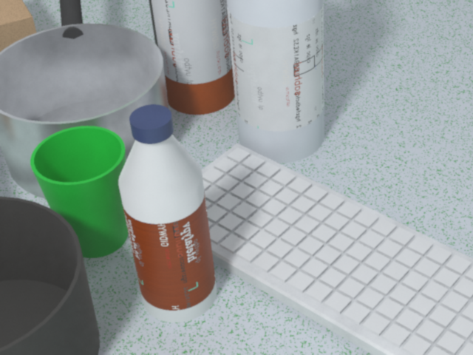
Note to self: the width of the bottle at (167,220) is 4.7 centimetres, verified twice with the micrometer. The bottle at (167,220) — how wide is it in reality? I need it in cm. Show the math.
Actual size ≈ 4.7 cm (as stated)
There's nothing to calculate: the width is 4.7 cm.
